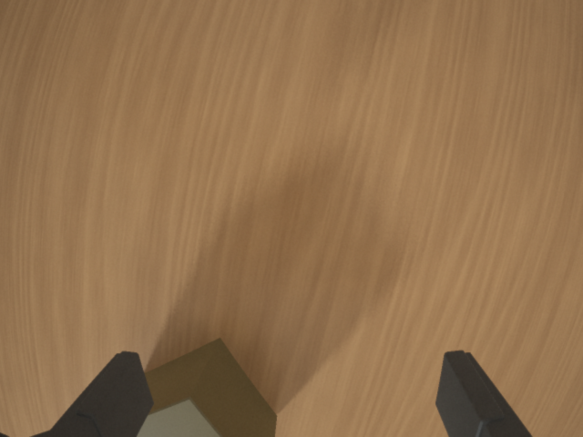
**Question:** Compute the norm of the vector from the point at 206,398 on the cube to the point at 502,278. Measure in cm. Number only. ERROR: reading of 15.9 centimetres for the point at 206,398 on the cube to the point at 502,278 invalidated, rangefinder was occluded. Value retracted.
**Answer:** 14.7

